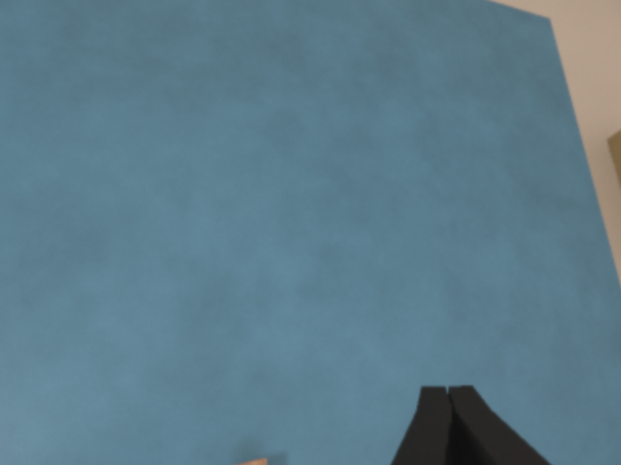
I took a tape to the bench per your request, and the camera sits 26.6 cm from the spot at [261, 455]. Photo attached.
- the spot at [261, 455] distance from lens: 26.6 cm
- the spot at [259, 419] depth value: 27.2 cm
